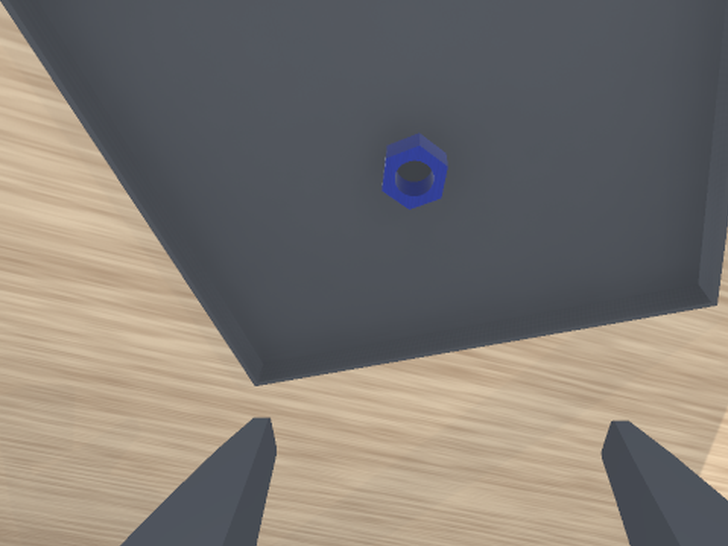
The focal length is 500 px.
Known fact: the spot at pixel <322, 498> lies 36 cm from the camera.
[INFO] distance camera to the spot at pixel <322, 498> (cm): 36
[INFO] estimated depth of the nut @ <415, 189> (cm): 19.9
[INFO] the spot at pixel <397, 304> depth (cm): 24.4
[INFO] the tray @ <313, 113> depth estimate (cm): 19.1
